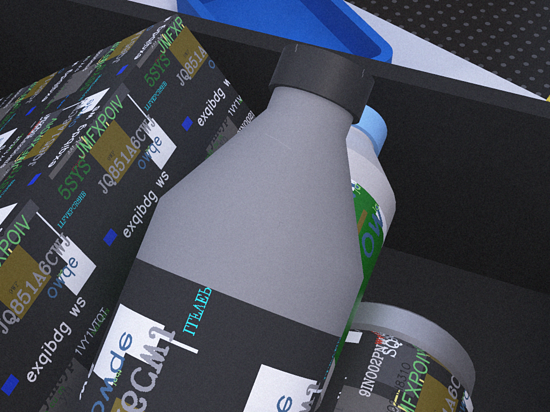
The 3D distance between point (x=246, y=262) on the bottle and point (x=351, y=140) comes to 14cm.
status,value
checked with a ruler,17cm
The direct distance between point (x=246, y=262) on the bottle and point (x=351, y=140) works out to 17cm.
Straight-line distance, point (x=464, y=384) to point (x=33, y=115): 27.4cm.
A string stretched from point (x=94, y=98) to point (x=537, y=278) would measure 30.1cm.
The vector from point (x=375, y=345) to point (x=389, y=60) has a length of 31.6cm.
